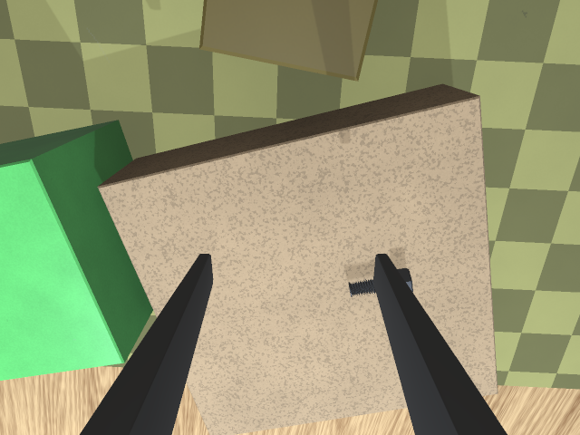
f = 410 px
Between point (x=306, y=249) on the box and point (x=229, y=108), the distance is 0.091 m.
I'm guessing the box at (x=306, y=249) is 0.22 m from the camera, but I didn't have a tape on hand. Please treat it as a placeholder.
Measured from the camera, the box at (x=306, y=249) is 0.206 m away.
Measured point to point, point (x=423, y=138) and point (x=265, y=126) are 0.091 m apart.
